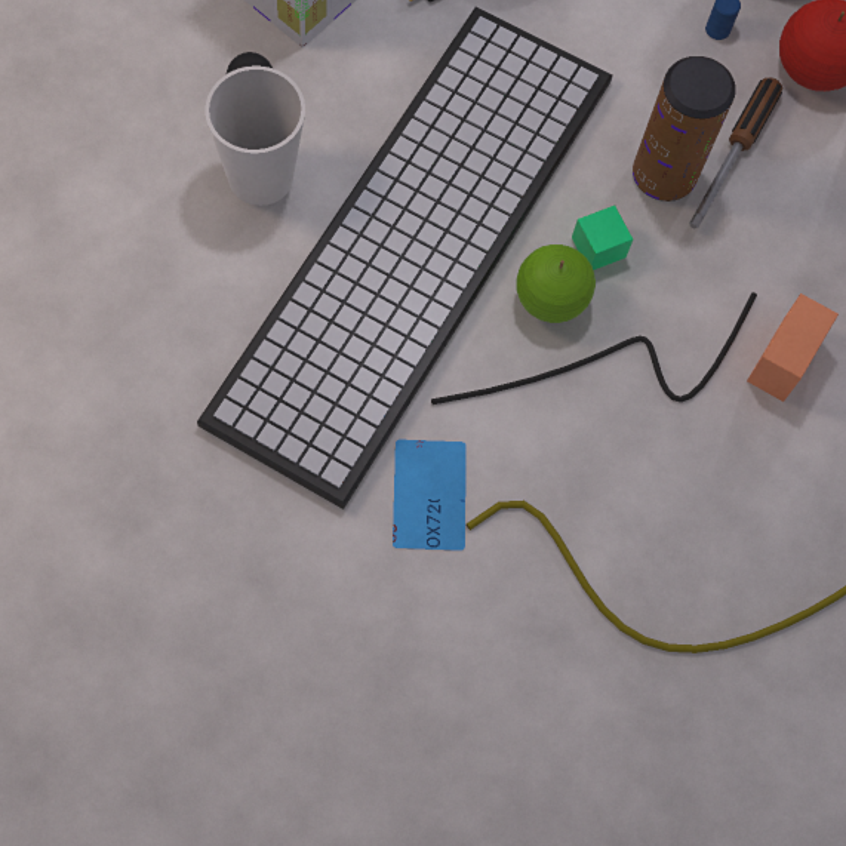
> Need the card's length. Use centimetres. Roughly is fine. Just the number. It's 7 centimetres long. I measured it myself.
7
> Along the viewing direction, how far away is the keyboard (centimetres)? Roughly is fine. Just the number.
103
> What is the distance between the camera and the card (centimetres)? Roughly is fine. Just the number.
98
